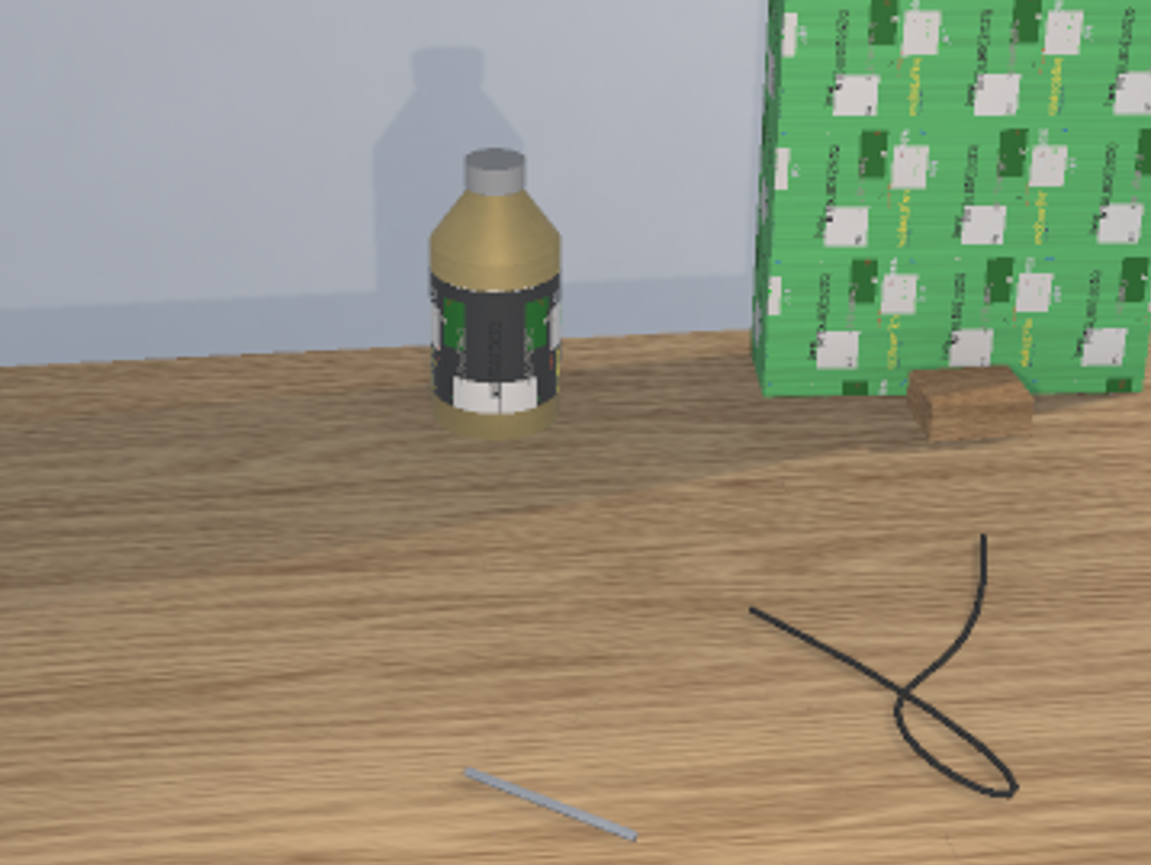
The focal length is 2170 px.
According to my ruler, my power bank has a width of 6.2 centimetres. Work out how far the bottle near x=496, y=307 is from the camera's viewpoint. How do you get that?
True size ≈ 6.1 cm
Endpoints: (432, 294), (557, 294)
Size in the image = 557 - 432 = 125 px
Depth = focal length · true size / size in the image = 2170 · 6.1 / 125 = 105.9 cm
